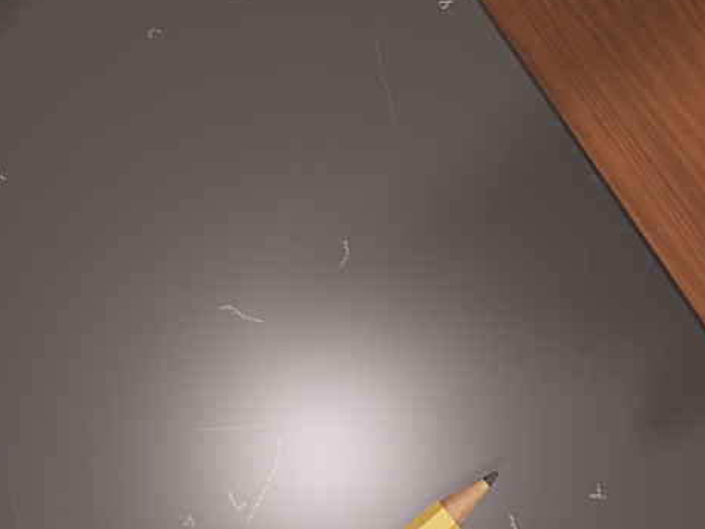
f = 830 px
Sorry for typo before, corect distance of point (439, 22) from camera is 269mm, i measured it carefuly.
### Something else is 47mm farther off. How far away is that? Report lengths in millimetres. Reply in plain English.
That would be 316mm.

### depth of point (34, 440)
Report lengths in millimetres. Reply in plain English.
In camera coordinates, point (34, 440) has a depth of 250mm.

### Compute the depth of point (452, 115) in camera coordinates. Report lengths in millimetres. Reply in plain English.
The distance from the camera to point (452, 115) is 261mm.

